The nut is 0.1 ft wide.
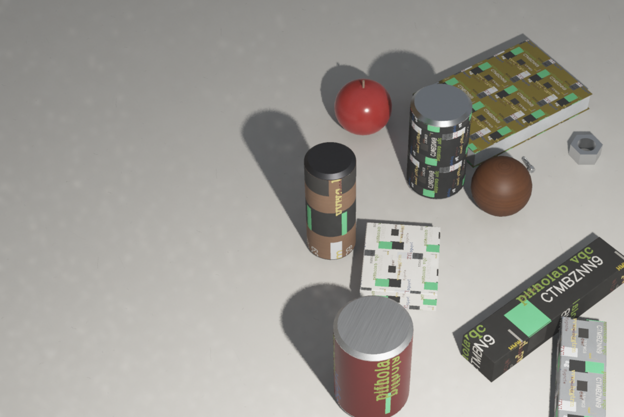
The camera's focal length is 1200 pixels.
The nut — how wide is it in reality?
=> 0.1 ft.
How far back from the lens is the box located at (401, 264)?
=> Roughly 3.5 ft.
